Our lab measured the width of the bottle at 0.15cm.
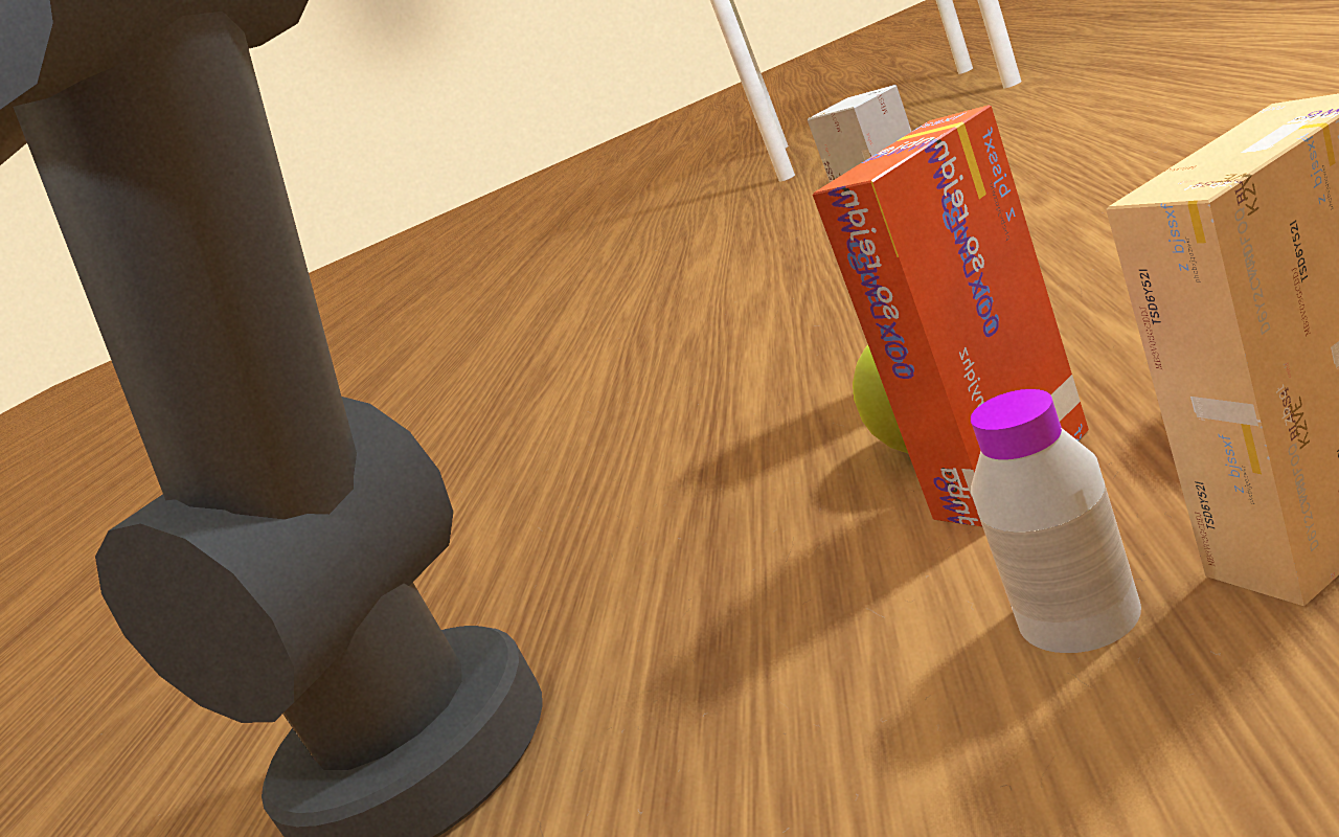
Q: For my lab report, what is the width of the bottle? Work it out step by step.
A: 0.15cm can't be right, so I'll go by the picture.
Distance ≈ 37.2 cm
Endpoints: (988, 541), (1109, 501)
Size in pixels = √((1109 - 988)² + (541 - 501)²) = 127 px
Focal length ≈ 990 px
Actual size = distance · size in pixels / focal length = 37.2 · 127 / 990 = 4.8 cm
